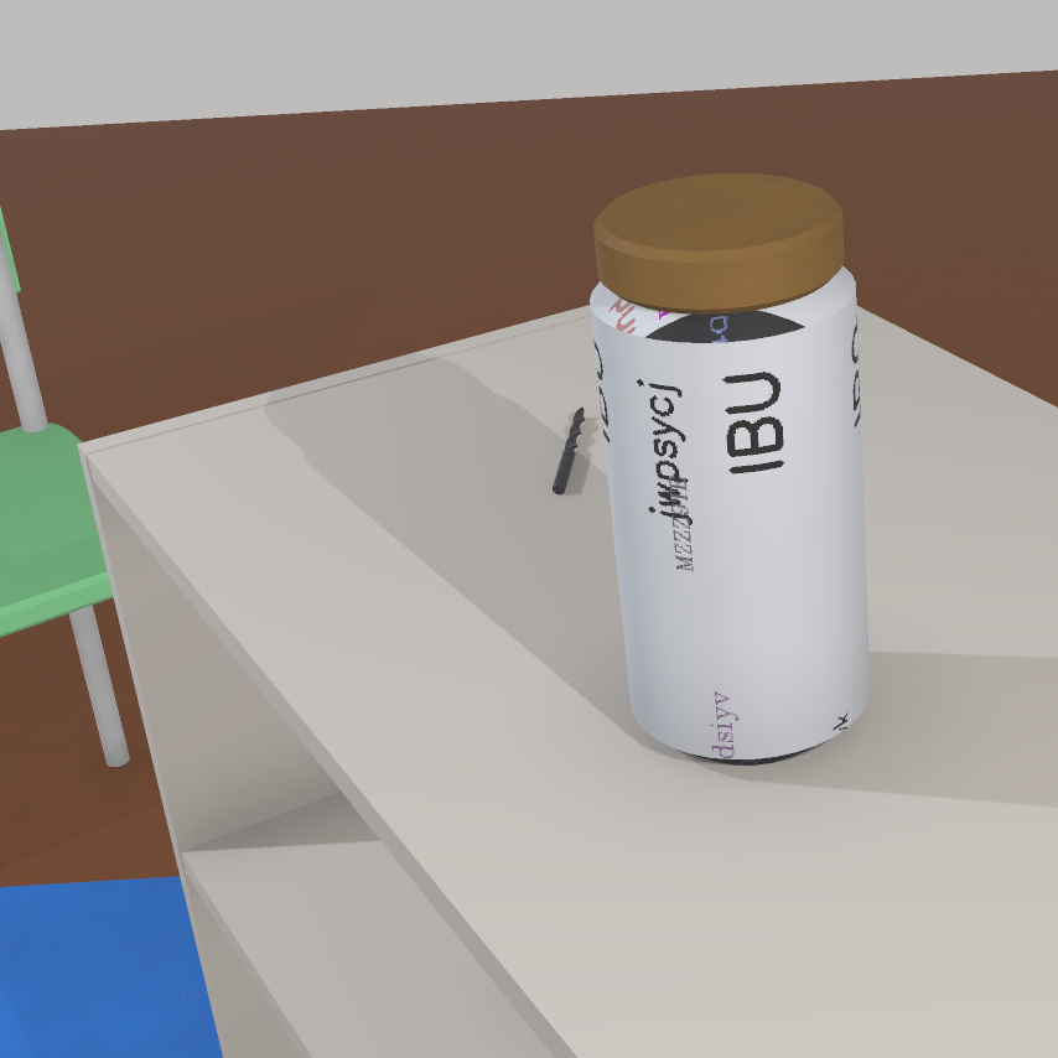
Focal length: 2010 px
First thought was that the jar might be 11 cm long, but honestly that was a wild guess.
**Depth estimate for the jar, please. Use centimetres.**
Roughly 46.1 cm.

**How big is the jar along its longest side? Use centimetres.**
around 14.5 cm

